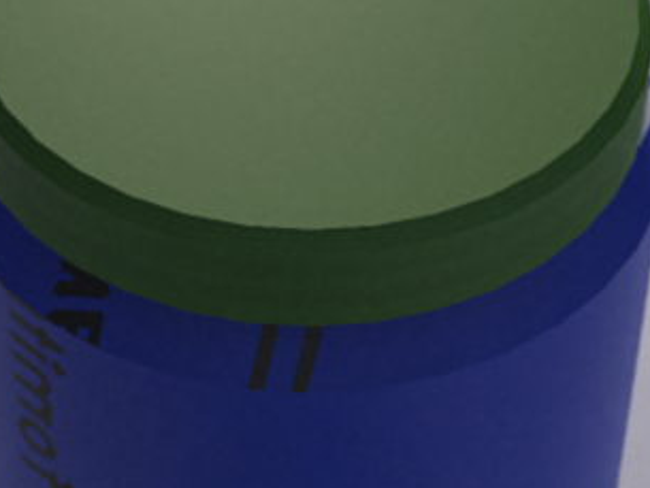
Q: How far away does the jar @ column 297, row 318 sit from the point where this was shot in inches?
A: 11.9
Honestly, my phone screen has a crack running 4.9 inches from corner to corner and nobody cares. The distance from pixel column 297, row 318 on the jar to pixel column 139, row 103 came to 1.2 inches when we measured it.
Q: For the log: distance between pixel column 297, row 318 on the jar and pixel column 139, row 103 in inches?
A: 1.2
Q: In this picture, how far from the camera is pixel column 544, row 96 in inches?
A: 12.3
